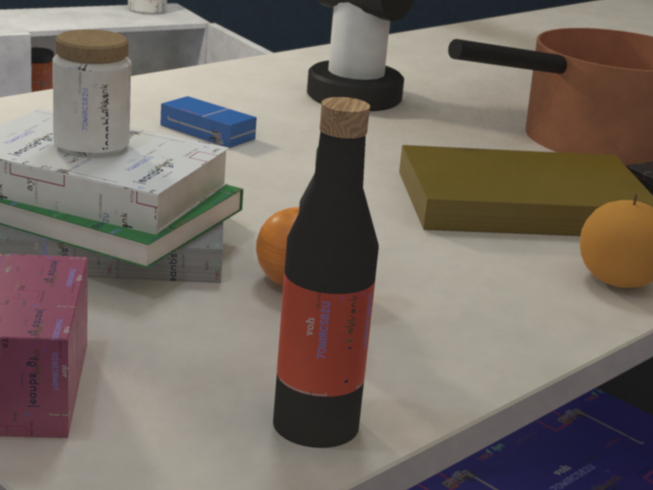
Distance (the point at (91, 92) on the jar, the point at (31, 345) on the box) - 31 cm.
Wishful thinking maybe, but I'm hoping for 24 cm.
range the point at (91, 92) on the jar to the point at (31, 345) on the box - 31 cm.
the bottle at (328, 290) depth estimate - 77 cm.
